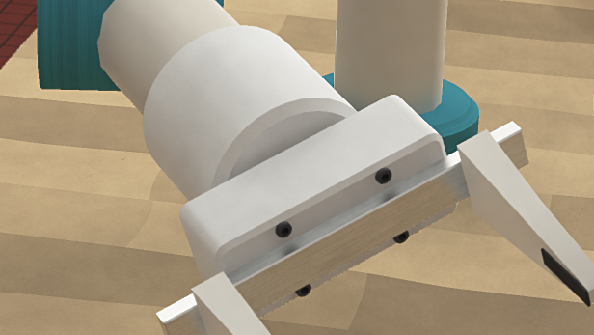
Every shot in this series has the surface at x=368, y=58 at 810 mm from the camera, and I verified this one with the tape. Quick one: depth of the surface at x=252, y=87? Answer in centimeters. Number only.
62.9
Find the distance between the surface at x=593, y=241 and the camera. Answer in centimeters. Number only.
80.2
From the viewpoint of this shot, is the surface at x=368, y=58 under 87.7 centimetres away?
Yes
